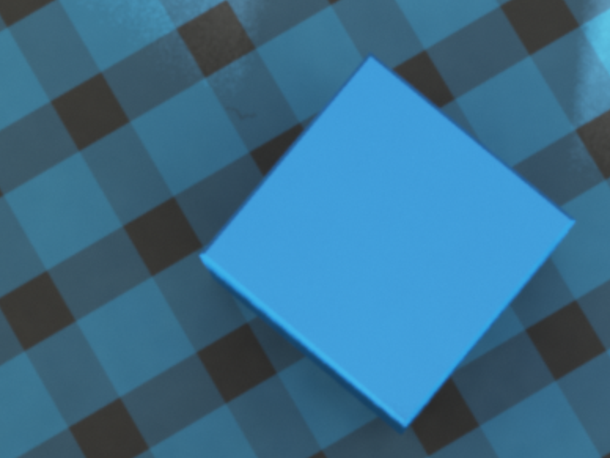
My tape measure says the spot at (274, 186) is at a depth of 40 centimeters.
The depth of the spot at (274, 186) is 40 centimeters.
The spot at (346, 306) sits 39.8 centimeters from the camera.
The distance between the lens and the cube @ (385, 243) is 39.9 centimeters.
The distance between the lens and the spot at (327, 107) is 40.1 centimeters.
